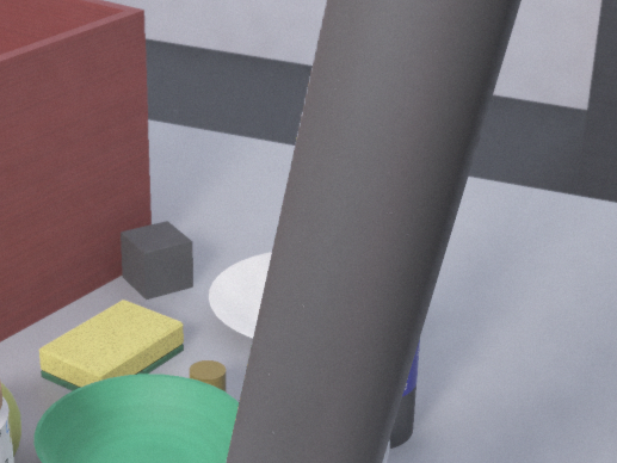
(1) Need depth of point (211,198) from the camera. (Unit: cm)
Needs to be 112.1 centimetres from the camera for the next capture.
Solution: About 128.3 centimeters.
